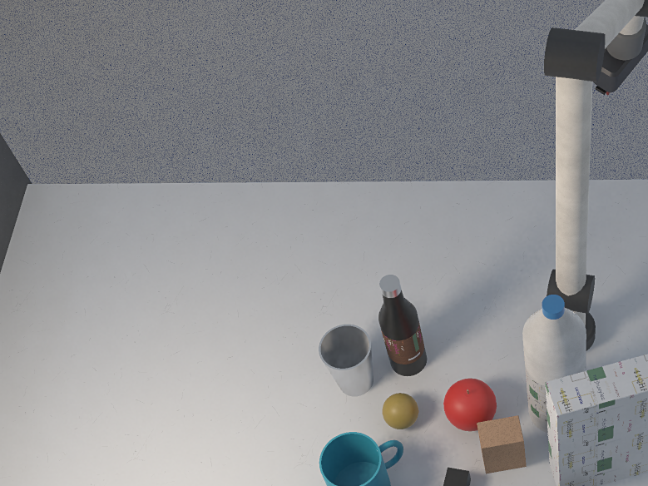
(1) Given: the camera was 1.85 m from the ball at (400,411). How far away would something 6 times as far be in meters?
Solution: That would be 11.1 m.
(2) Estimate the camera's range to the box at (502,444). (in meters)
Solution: 1.76 m.
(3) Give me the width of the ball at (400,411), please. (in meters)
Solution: 0.05 m
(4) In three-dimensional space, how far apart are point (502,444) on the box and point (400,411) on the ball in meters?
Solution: It comes to 0.18 m.
